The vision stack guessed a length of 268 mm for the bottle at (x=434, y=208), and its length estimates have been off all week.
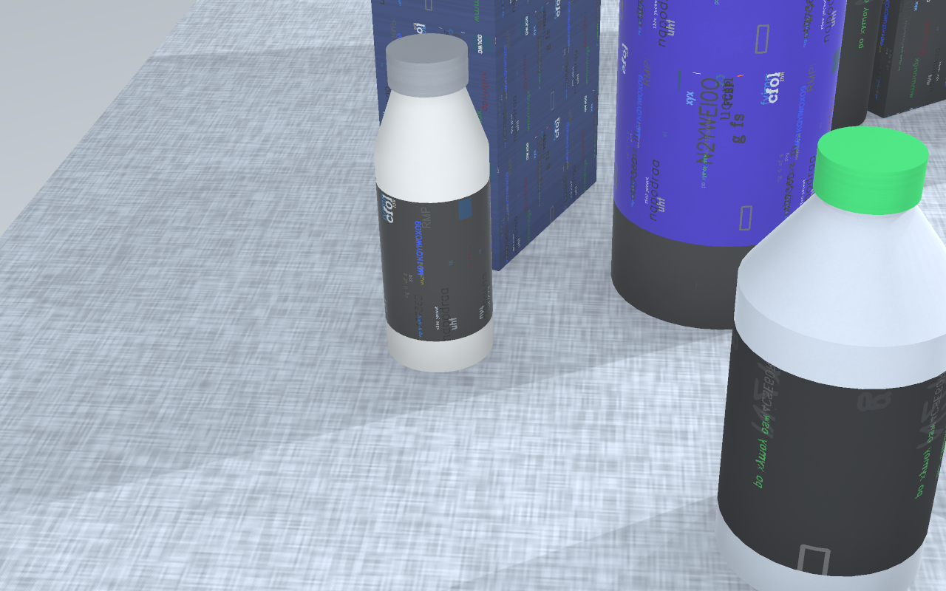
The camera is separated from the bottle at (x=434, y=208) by 499 mm.
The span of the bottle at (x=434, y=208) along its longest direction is 134 mm.
